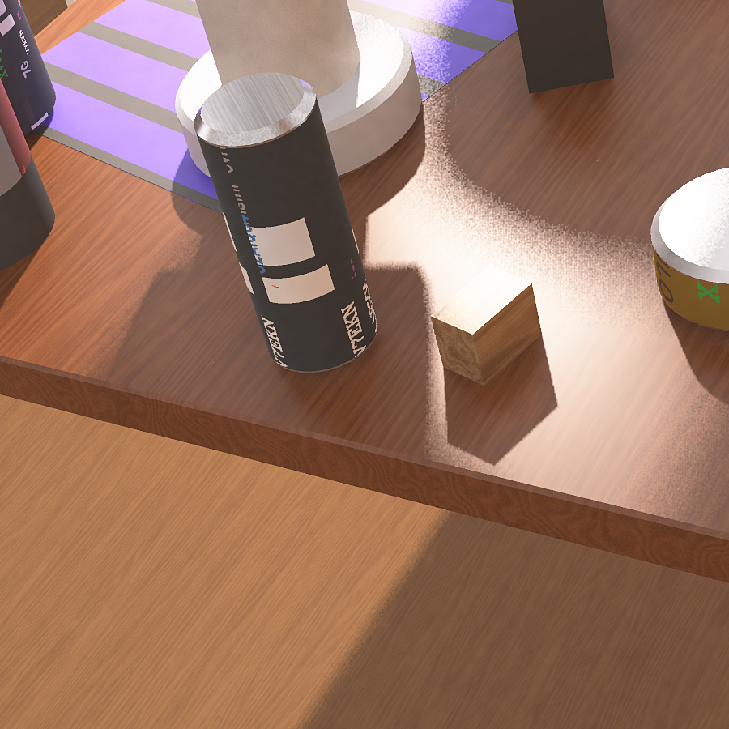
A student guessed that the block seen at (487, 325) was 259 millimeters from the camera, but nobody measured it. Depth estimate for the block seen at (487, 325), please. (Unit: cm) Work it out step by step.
Real size ≈ 5.4 cm
Edges: (442, 364), (531, 284)
Size in the image = sqrt((531 - 442)^2 + (364 - 284)^2) = 120 px
Focal length ≈ 1740 px
Distance from the camera = focal length * real size / size in the image = 1740 * 5.4 / 120 = 78.3 cm
